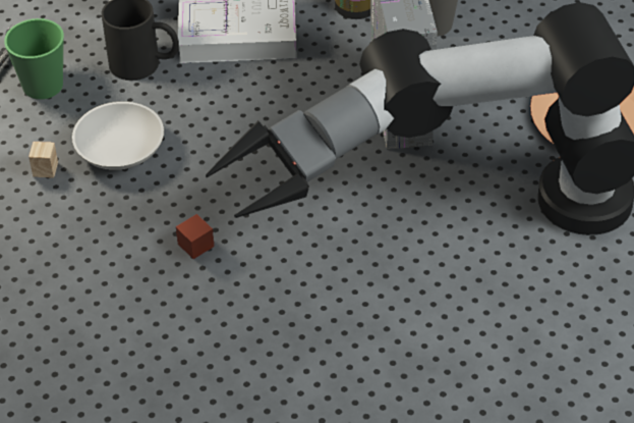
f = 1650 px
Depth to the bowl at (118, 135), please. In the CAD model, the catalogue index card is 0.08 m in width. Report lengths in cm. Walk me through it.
True size: about 12.4 cm
Edges: (72, 136), (162, 136)
Apparent size = 162 - 72 = 90 px
Distance from the camera = focal length * true size / apparent size = 1650 * 12.4 / 90 = 227.3 cm
